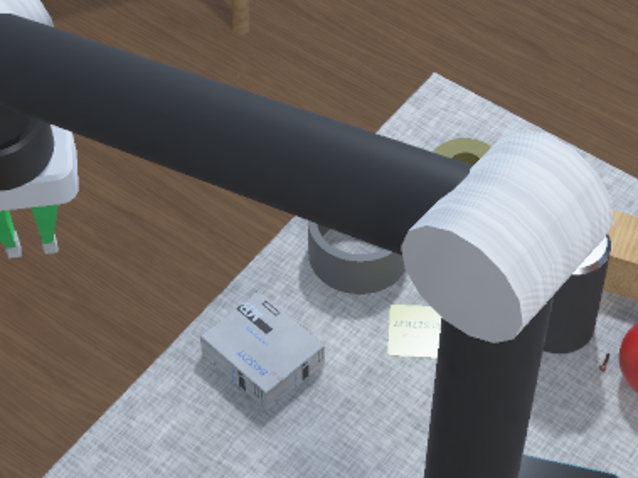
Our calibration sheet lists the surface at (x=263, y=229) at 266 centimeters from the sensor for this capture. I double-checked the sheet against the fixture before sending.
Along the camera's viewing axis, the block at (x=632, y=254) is 153 centimeters out.
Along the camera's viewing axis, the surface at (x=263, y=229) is 266 centimeters out.
